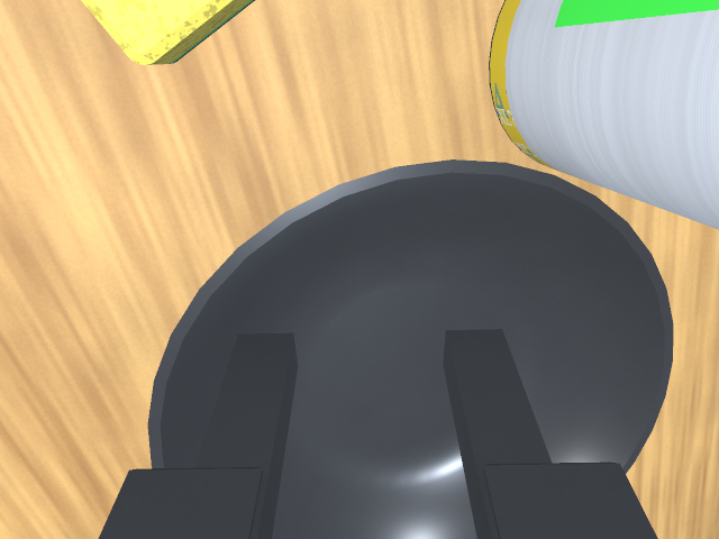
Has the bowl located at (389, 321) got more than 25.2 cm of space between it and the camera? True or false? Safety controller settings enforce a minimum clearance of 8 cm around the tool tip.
false
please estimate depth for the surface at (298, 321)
The camera is 15.5 cm from the surface at (298, 321).
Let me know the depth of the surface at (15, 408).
It's about 15.2 cm away.
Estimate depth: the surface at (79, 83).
12.2 cm.
